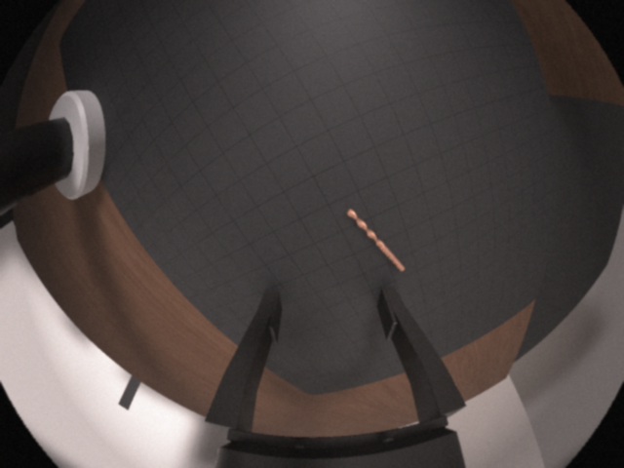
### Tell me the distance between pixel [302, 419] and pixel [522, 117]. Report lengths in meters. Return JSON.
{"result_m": 0.554}

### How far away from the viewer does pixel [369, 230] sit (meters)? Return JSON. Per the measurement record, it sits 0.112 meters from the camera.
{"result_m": 0.112}

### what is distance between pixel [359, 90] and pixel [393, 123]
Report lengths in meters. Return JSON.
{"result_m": 0.023}

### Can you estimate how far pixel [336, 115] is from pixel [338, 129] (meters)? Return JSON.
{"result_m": 0.007}

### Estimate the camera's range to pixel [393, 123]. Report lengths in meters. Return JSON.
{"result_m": 0.088}

